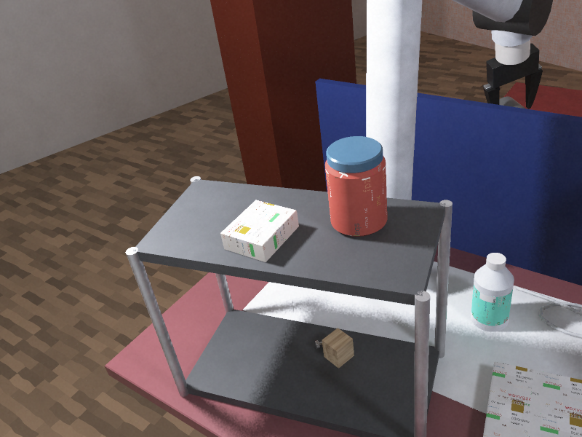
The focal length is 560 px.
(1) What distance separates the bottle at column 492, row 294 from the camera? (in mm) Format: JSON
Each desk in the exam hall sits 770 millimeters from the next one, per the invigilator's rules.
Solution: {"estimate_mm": 928}
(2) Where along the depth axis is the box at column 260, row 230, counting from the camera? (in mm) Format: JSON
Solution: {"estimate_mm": 728}
